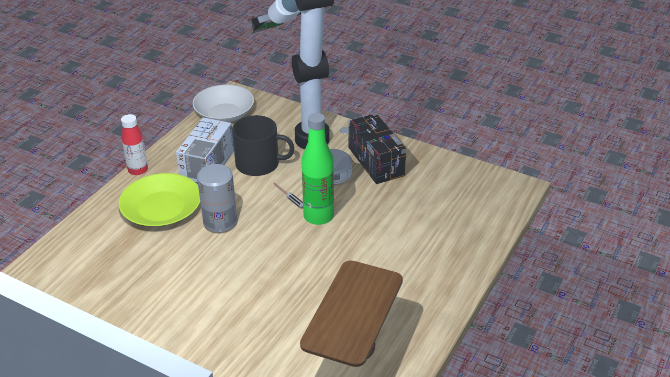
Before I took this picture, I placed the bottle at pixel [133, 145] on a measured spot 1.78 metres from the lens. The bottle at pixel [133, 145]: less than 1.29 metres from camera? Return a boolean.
false
